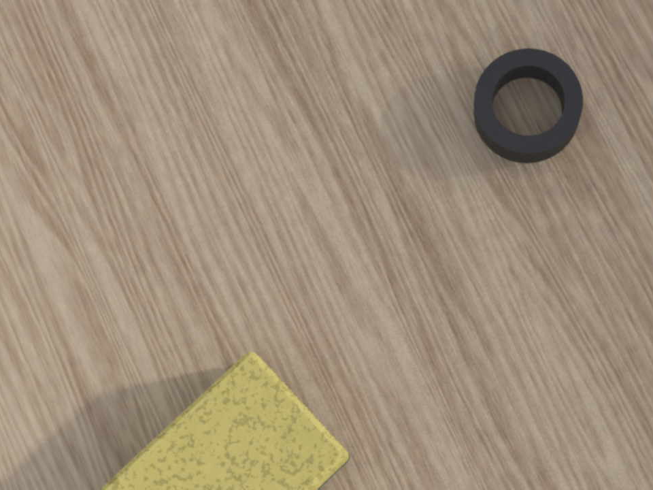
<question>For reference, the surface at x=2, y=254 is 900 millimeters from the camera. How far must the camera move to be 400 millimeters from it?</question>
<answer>500 millimeters</answer>
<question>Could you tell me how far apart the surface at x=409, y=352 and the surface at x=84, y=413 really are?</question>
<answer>190 millimeters</answer>
